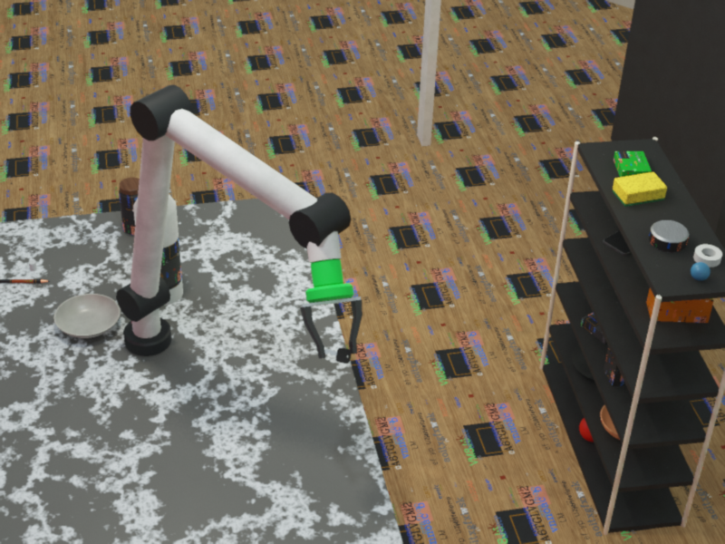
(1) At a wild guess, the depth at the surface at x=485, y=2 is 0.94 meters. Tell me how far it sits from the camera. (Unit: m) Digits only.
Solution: 5.49
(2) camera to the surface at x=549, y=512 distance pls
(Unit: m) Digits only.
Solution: 3.17
